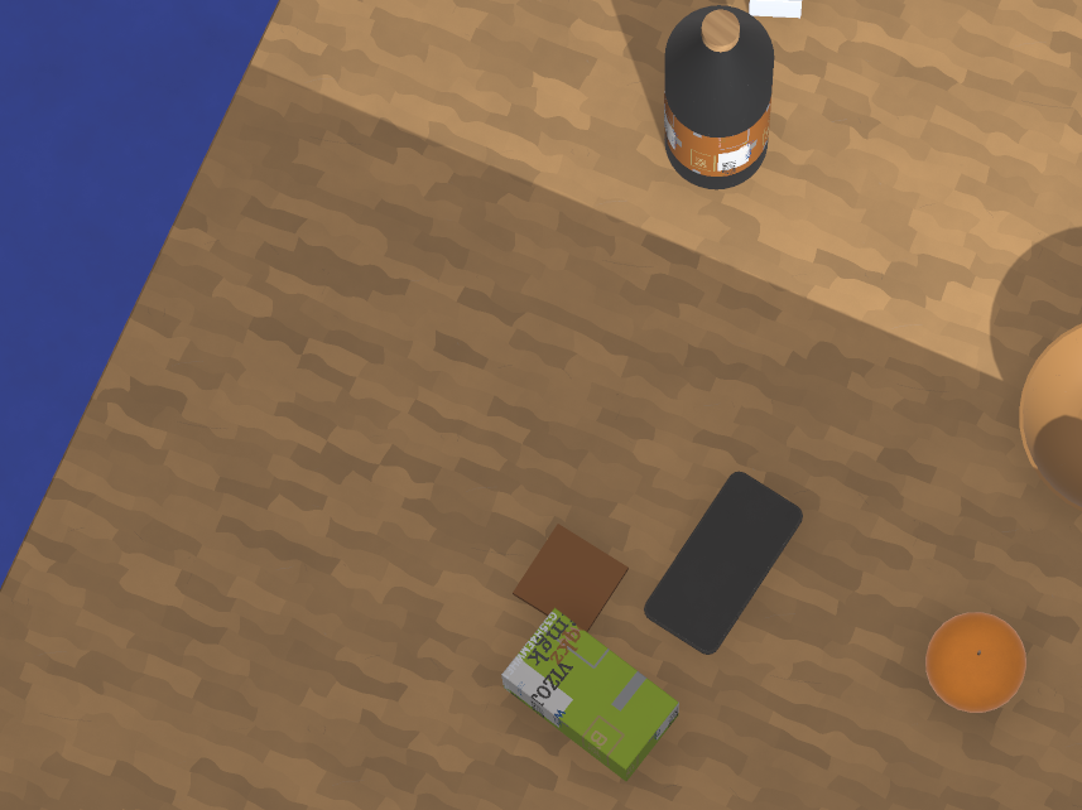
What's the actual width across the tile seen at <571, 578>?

0.07 meters

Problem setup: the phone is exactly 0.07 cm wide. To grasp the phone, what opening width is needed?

About 0.07 meters, going by the photo. Is 0.07 cm a typo?

